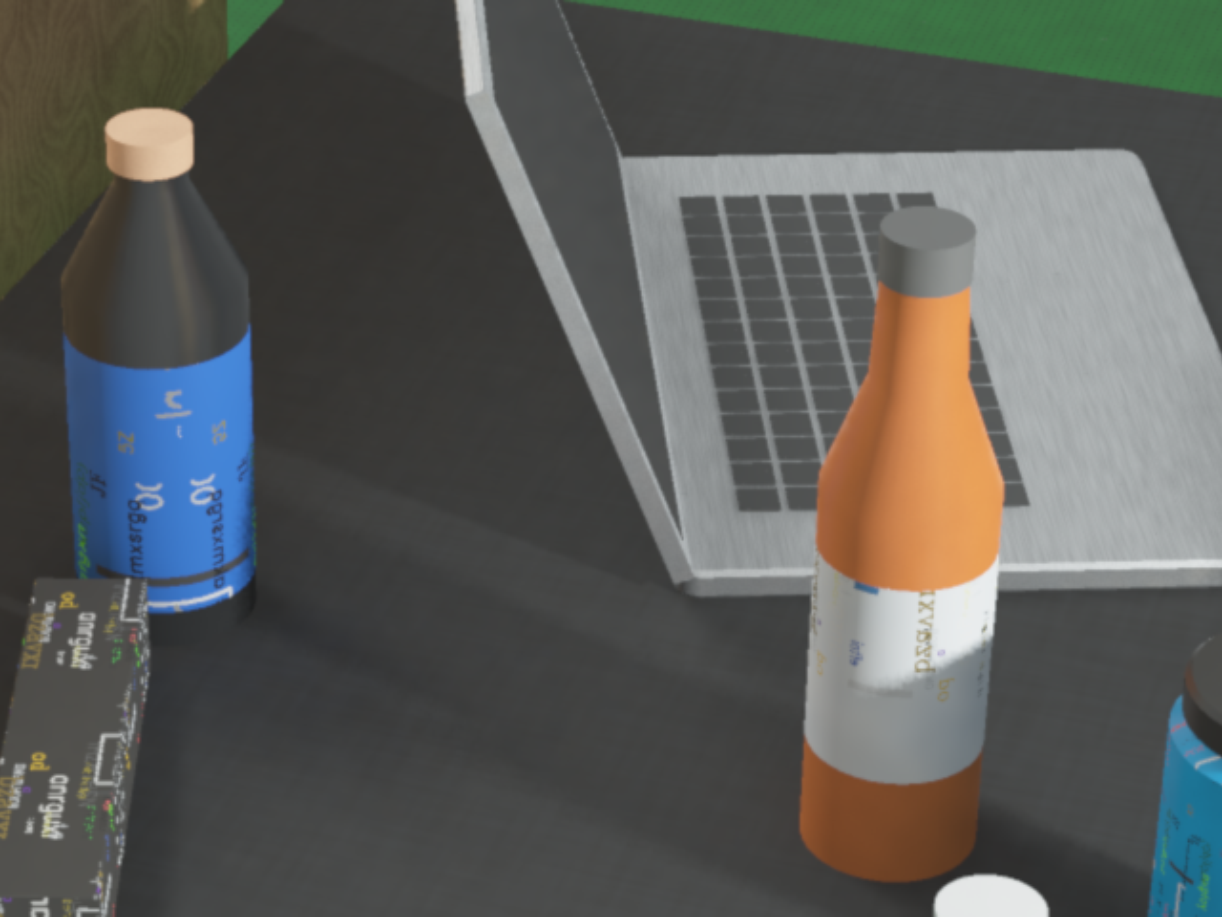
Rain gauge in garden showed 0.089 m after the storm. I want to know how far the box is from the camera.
1.38 m
